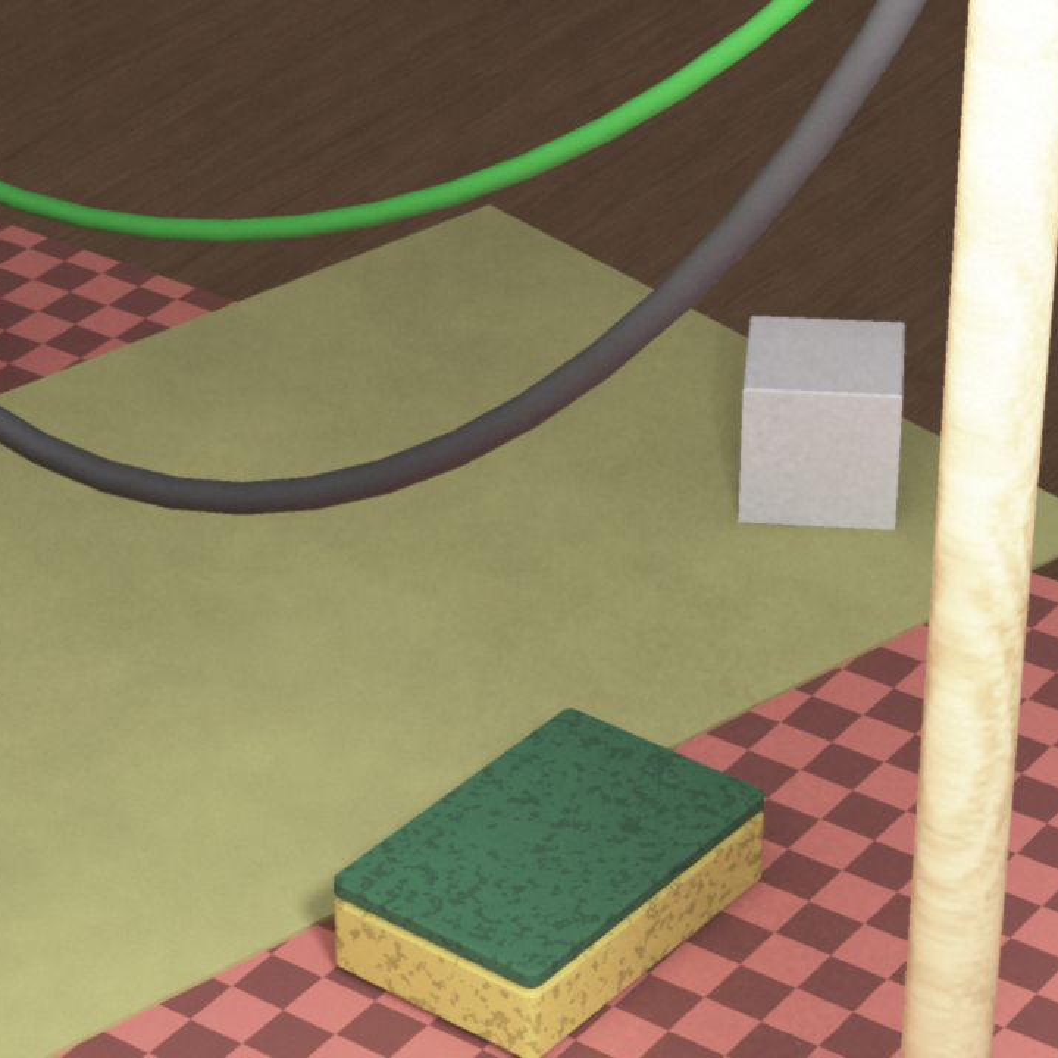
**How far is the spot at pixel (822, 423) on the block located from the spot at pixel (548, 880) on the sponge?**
242 millimetres

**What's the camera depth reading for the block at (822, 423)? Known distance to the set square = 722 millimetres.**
1202 millimetres

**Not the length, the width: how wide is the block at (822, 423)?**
48 millimetres

